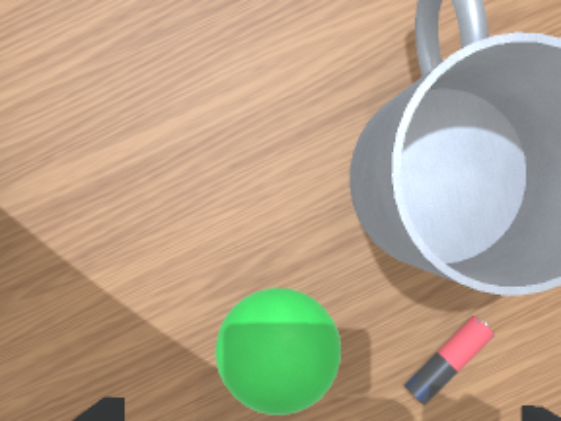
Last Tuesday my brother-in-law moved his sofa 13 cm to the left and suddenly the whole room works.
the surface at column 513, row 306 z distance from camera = 28.7 cm
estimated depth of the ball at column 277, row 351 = 22.5 cm
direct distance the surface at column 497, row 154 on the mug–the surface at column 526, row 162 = 1.5 cm
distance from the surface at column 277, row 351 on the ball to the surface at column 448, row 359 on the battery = 9.8 cm
